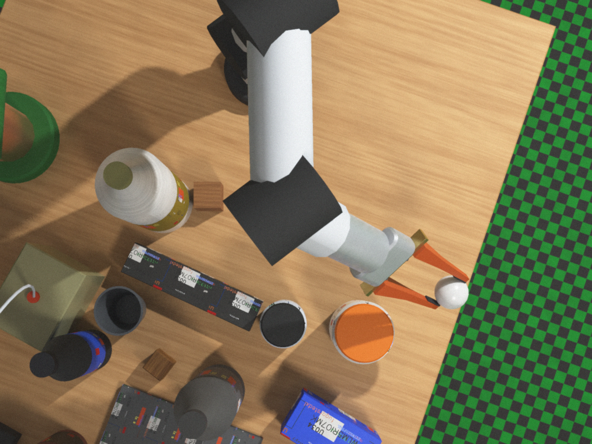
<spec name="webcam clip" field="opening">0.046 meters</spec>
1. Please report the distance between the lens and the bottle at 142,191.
0.941 meters
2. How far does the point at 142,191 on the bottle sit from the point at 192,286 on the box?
0.258 meters
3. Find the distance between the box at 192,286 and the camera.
1.162 meters
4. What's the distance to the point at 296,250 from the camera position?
1.203 meters
